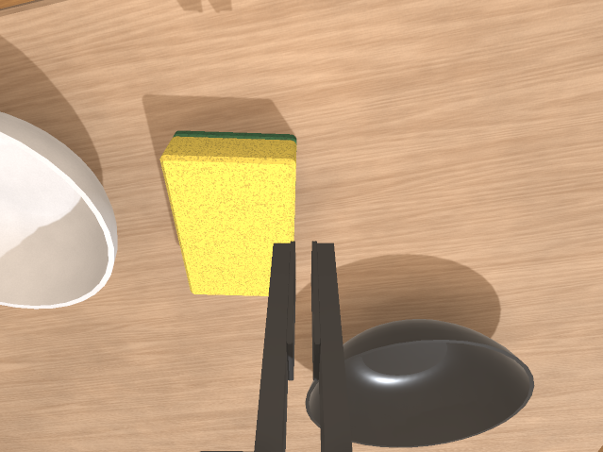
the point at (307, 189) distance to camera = 22.6cm
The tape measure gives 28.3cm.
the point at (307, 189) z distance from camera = 28.3cm
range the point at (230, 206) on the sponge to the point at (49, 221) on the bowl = 16cm
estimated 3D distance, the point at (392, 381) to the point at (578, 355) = 20.8cm
